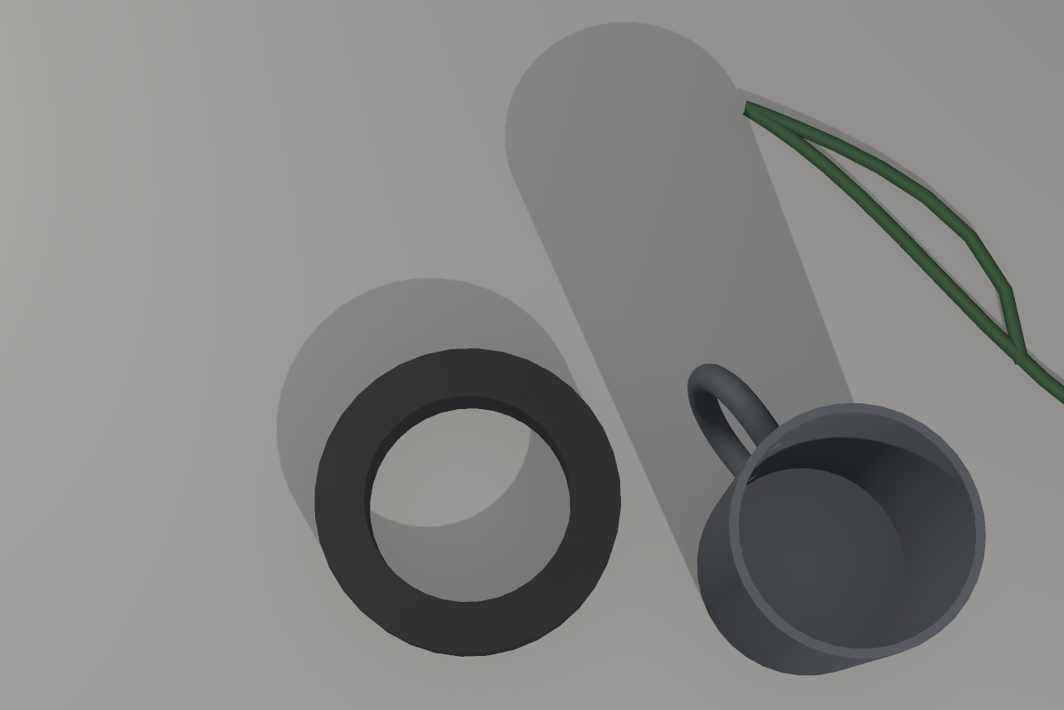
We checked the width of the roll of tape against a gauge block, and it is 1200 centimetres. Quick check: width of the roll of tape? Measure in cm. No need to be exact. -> It looks closer to 11 centimetres, so I'd double-check that 1200 centimetres.
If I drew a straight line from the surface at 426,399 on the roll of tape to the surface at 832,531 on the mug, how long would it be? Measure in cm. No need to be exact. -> 16 centimetres
